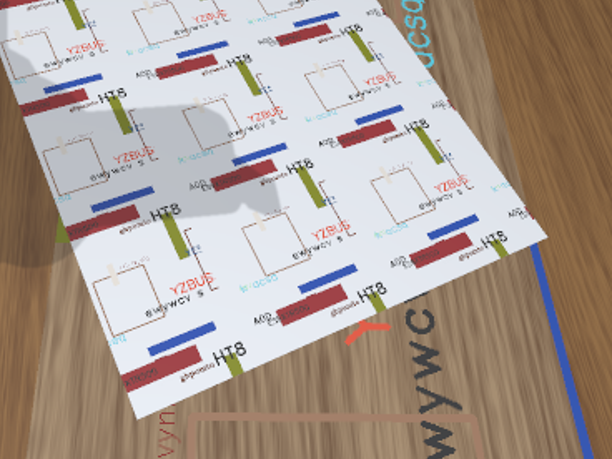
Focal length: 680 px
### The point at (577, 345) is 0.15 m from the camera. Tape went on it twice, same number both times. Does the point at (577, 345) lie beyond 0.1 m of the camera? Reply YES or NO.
YES

